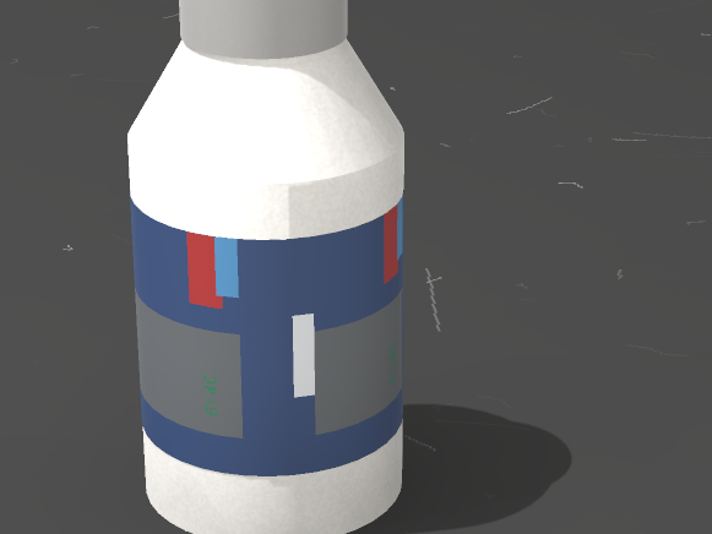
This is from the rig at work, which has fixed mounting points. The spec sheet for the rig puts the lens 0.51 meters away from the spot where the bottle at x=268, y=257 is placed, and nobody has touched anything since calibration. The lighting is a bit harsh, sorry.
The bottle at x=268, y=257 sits 0.51 meters from the camera.
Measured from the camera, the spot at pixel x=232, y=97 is 0.506 meters away.
